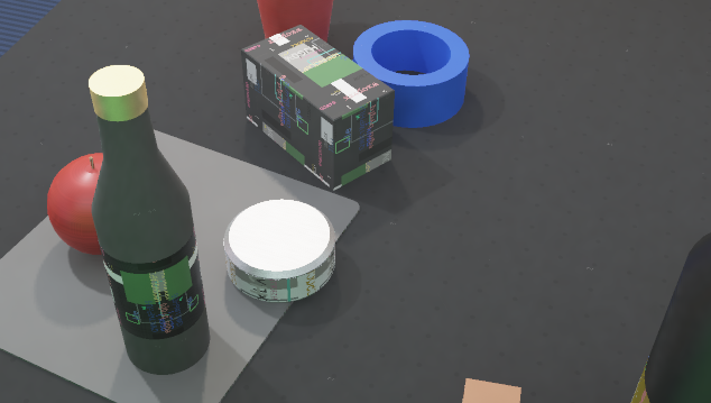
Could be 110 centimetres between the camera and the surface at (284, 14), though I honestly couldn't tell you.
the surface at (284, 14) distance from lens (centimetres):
88
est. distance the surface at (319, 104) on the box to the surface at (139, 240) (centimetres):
24
